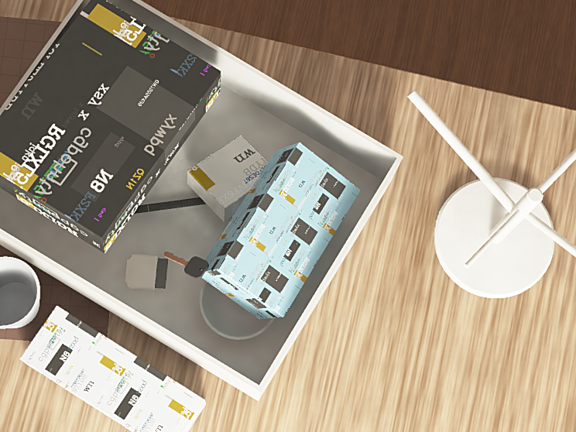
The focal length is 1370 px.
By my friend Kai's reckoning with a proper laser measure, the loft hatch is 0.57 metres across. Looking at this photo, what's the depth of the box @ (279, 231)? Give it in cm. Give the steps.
Real size ≈ 18.1 cm
Edge pixels: (235, 301), (325, 162)
Size in the image = √((325 − 235)² + (301 − 162)²) = 166 px
Depth = focal length × real size ÷ size in the image = 1370 × 18.1 ÷ 166 = 149.4 cm
